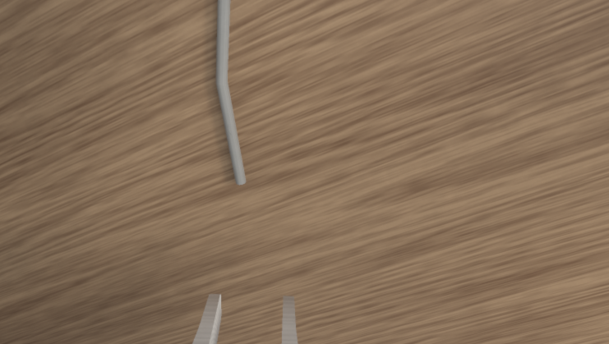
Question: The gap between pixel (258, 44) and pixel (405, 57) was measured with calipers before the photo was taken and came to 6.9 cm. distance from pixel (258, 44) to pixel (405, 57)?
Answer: The answer is 6.9 cm.

